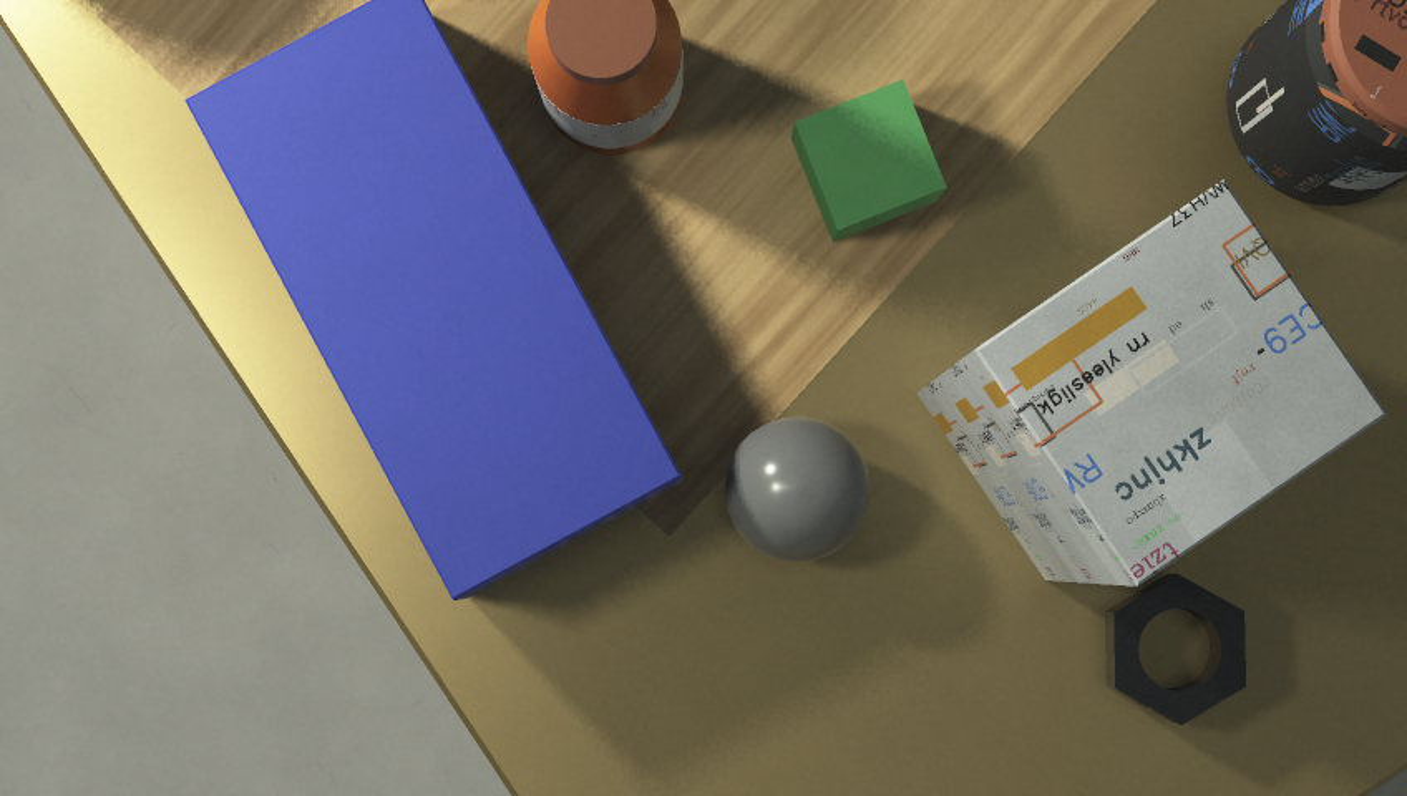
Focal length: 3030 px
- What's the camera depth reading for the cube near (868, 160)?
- 88.3 cm
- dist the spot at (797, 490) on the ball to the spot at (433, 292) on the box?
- 11.8 cm
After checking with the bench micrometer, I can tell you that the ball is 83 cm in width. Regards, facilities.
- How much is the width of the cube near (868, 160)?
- 3.6 cm
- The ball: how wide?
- That 83 cm doesn't fit this picture. I'd estimate 4.1 cm.
